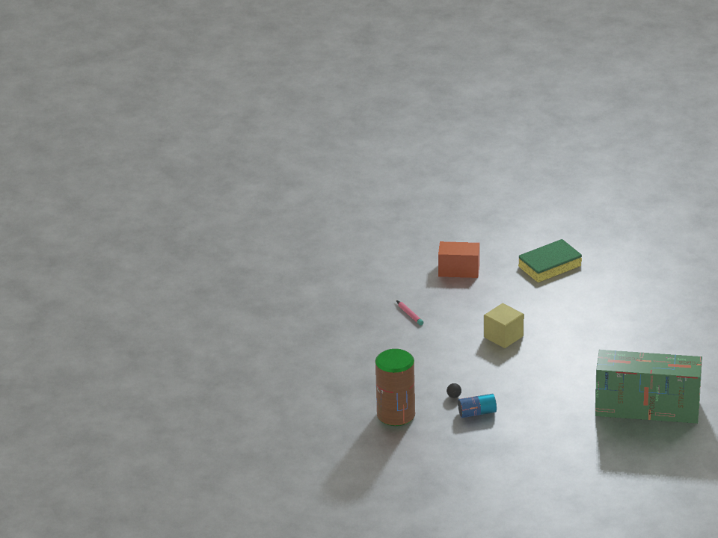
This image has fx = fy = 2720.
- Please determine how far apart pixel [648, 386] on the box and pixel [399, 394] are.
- 0.42 m
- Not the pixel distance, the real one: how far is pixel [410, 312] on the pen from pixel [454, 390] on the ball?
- 0.26 m
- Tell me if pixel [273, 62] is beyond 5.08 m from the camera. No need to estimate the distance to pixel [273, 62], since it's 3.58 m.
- no
